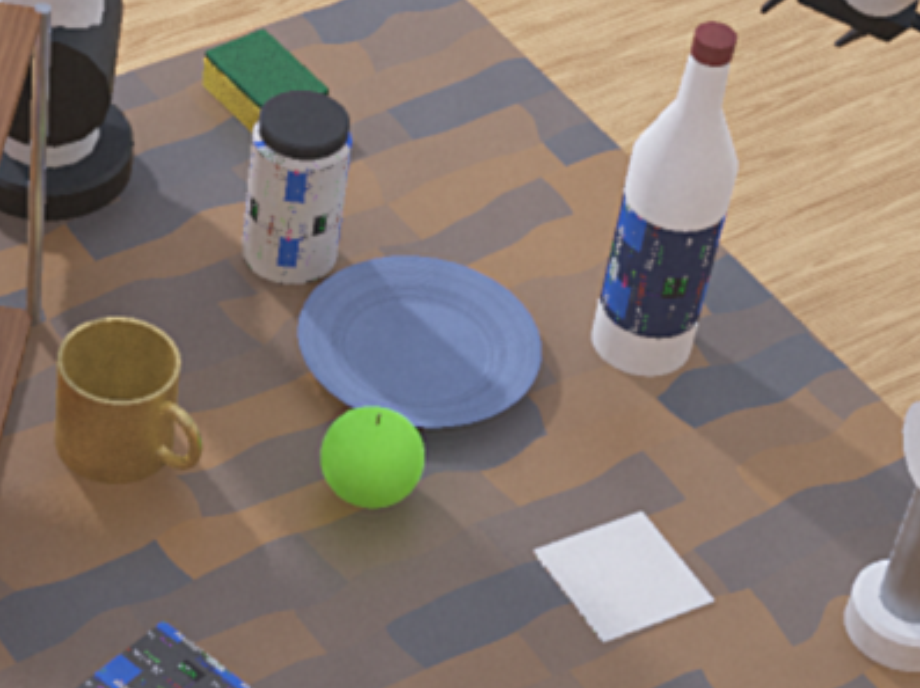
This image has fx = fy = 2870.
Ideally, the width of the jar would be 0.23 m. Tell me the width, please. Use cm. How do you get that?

Distance: about 219.0 cm
Edge pixels: (248, 181), (344, 192)
Span in pixels = sqrt((344 - 248)^2 + (192 - 181)^2) = 97 px
Physical span = distance * span in pixels / focal length = 219.0 * 97 / 2870 = 7.4 cm
